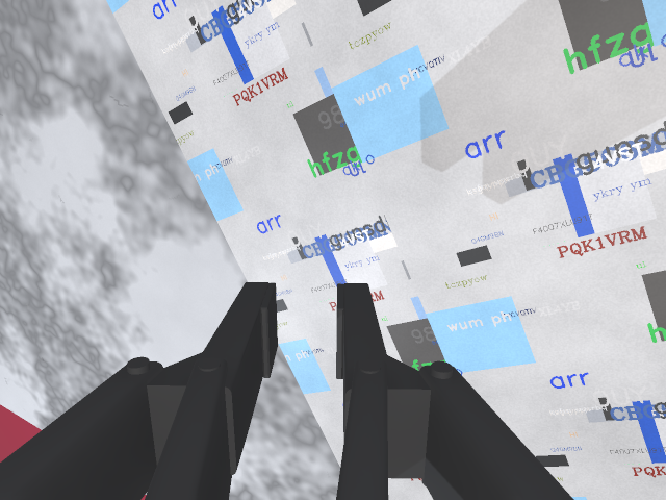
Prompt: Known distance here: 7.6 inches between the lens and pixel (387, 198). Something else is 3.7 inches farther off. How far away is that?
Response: 11.3 inches.

